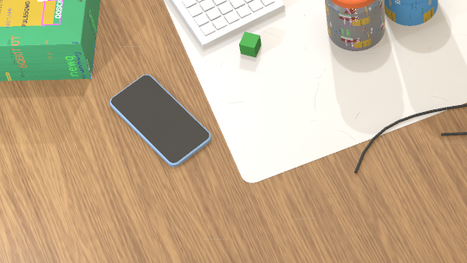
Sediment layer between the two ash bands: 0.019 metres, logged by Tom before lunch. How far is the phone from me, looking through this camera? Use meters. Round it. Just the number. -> 2.2
